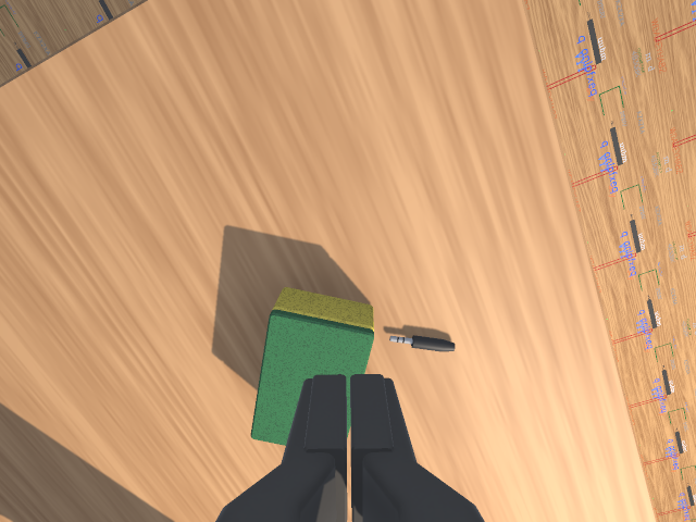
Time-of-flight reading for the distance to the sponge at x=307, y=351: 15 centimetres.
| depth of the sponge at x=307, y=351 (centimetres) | 15 |
